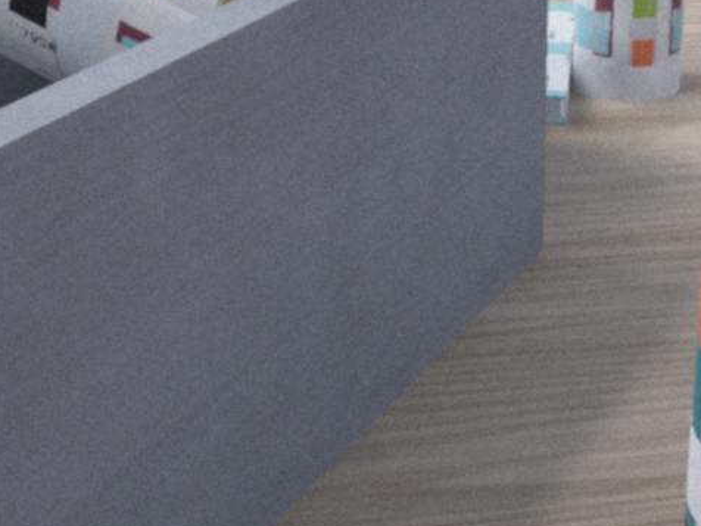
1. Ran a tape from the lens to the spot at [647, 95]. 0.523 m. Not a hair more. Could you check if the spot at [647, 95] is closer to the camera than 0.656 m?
Yes.
